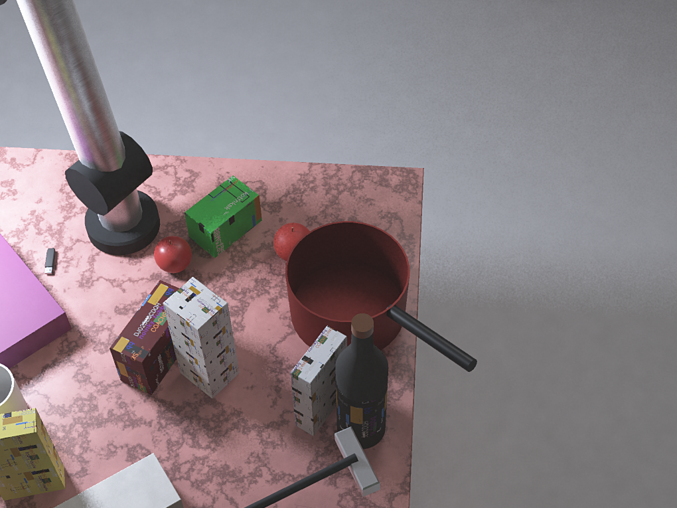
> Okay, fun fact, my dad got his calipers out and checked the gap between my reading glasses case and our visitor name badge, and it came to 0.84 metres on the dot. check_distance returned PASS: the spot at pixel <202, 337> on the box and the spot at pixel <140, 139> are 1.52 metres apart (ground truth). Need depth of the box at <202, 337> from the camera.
1.61 metres
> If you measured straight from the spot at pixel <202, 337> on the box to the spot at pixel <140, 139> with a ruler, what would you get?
1.52 metres
